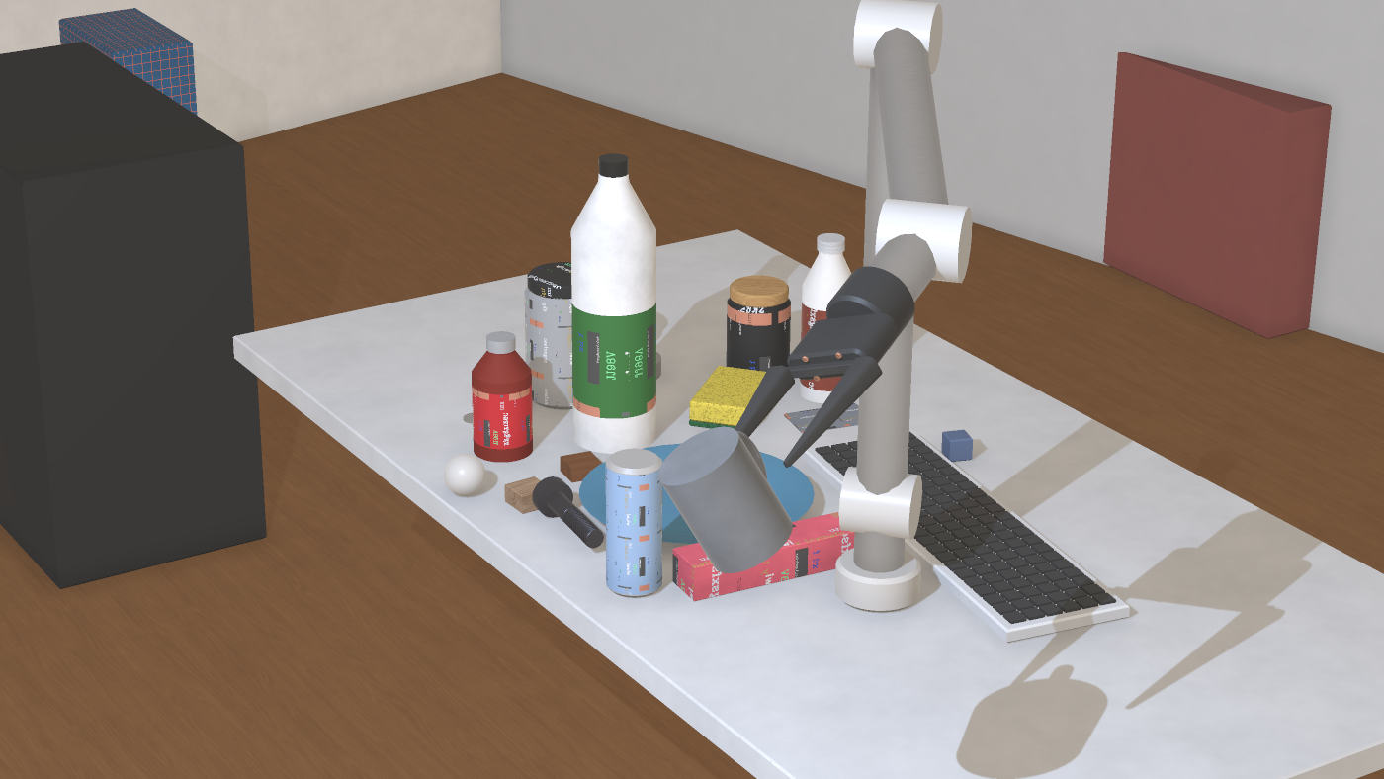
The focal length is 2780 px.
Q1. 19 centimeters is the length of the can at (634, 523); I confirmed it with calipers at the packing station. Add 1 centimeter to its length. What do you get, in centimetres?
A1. 20 centimeters

